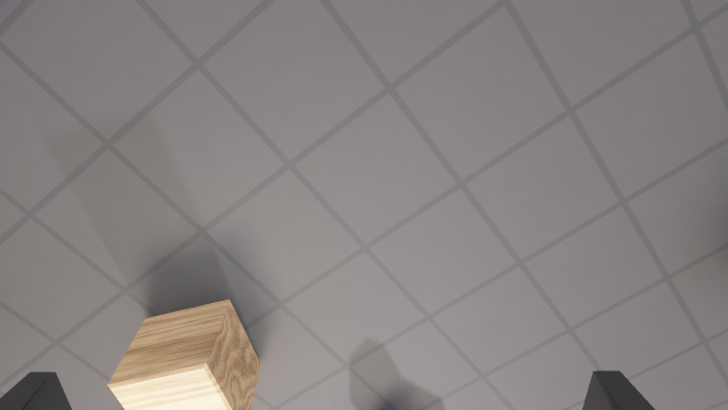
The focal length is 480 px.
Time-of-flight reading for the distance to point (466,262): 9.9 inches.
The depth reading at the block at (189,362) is 8.6 inches.
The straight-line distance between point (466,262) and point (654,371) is 5.8 inches.
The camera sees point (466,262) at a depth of 9.9 inches.
